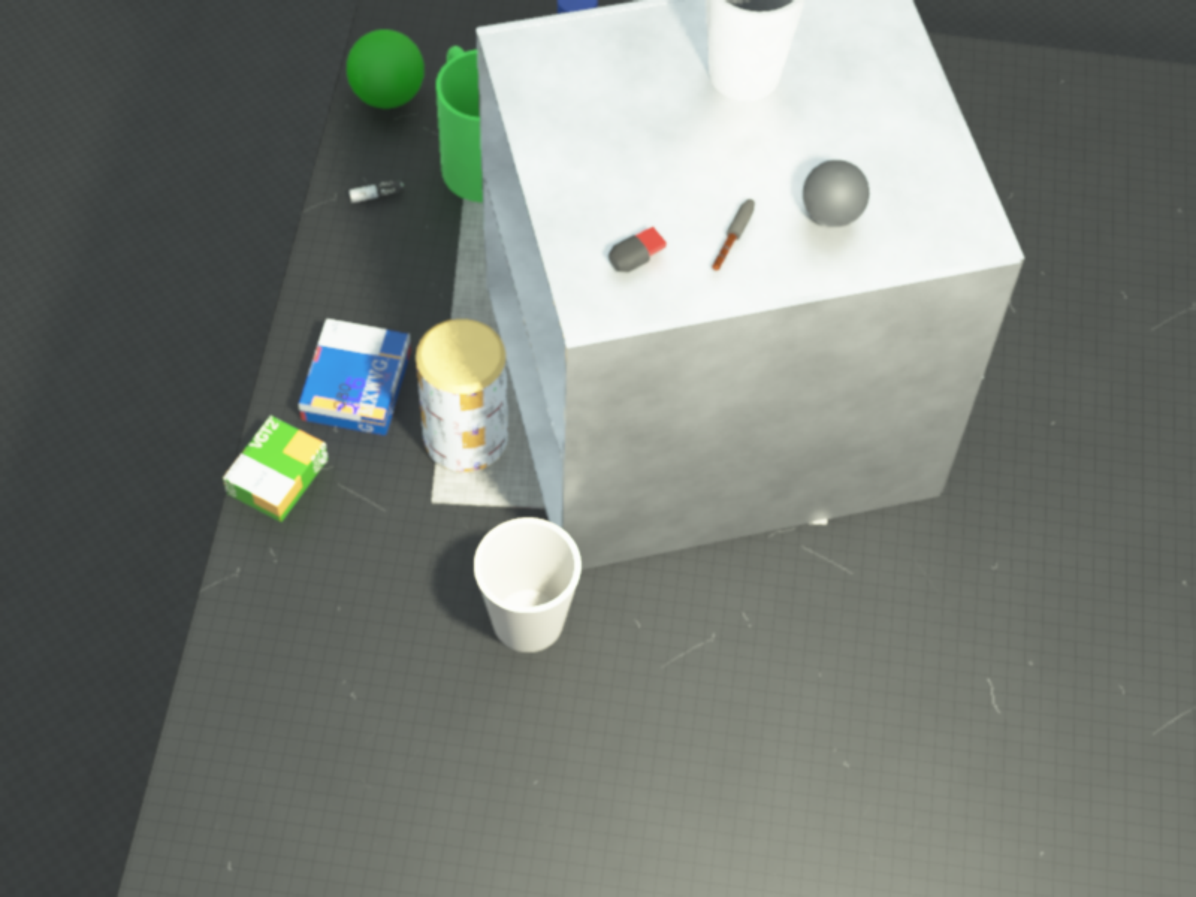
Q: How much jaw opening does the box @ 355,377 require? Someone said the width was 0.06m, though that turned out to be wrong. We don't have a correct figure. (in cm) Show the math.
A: Depth ≈ 159.2 cm
Endpoints: (312, 364), (398, 389)
Size in the image = √((398 − 312)² + (389 − 364)²) = 90 px
Focal length ≈ 2020 px
Real size = depth × size in the image / focal length = 159.2 × 90 / 2020 = 7.1 cm
